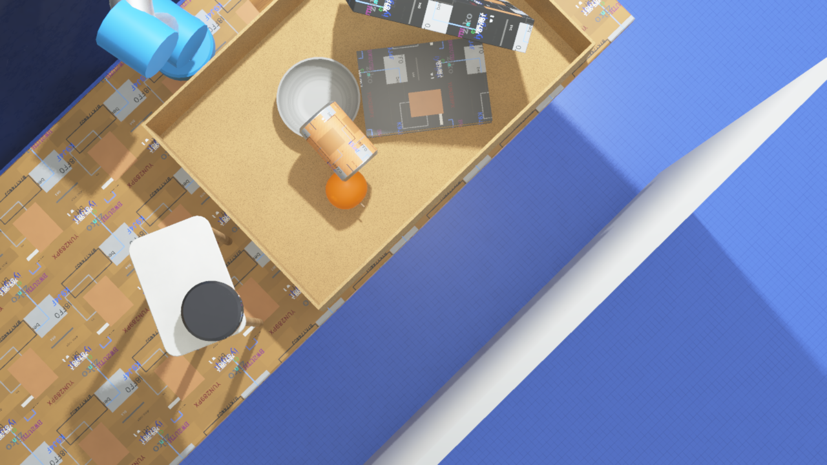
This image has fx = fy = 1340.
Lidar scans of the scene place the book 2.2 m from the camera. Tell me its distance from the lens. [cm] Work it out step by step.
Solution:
Depth = 220.0 cm, as given
Answer: 220.0 cm
